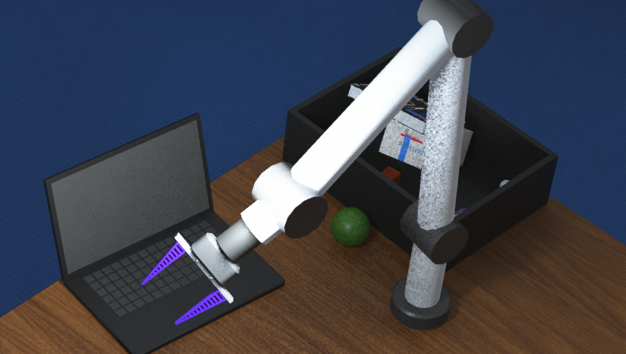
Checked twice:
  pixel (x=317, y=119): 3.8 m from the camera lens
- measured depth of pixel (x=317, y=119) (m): 3.8
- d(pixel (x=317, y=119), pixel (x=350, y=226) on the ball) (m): 0.3
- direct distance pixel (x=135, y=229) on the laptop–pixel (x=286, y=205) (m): 0.6
